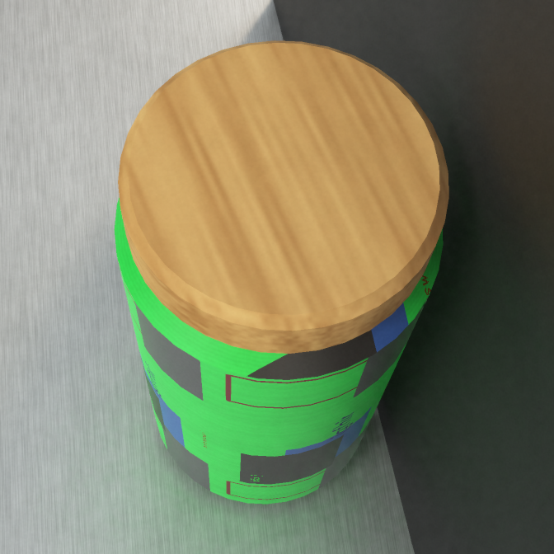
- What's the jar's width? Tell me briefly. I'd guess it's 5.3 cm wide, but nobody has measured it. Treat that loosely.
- 5.9 cm
